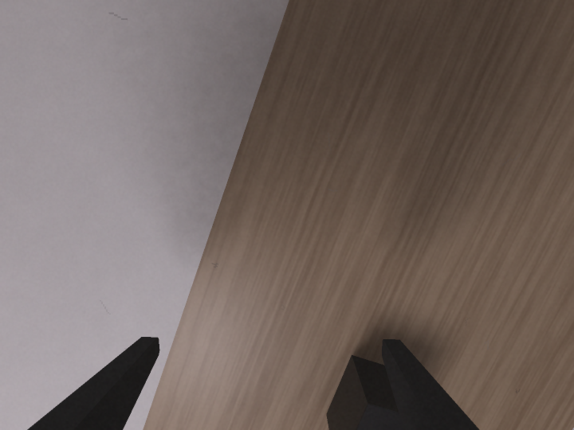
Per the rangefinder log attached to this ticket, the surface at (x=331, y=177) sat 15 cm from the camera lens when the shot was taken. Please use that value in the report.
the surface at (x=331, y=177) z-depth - 15 cm
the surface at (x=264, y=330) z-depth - 16.3 cm
